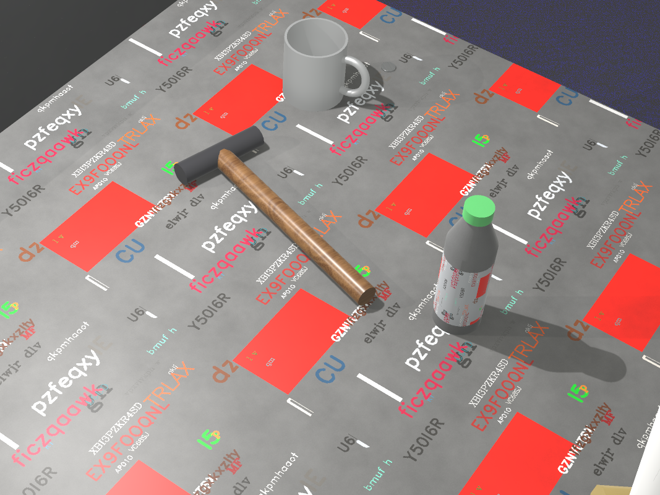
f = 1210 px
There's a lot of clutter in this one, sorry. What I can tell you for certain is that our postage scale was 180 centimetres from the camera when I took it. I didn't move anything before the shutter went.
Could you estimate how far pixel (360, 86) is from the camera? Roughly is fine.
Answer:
147 centimetres
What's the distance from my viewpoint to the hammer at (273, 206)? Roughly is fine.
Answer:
135 centimetres
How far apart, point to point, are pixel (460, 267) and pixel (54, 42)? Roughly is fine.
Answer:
69 centimetres
